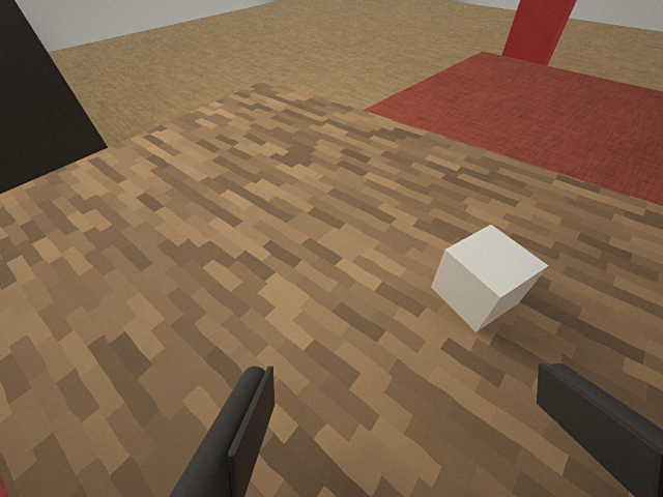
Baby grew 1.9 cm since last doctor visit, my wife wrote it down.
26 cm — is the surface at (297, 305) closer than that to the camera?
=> yes
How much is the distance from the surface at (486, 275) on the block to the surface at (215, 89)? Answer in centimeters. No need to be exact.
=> 266 cm
